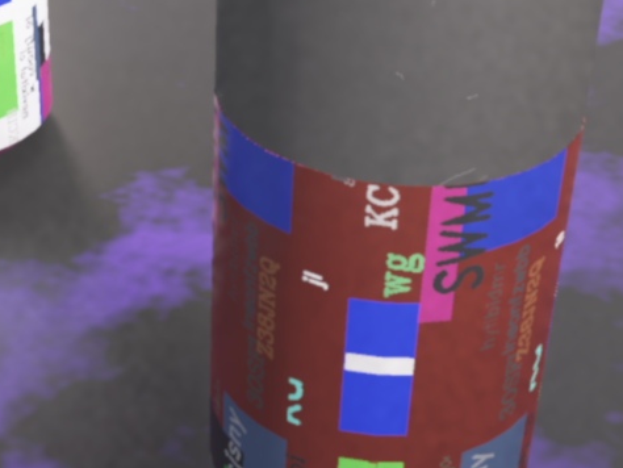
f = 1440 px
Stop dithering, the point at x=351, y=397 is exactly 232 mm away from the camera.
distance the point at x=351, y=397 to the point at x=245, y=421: 25 mm
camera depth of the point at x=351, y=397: 232 mm
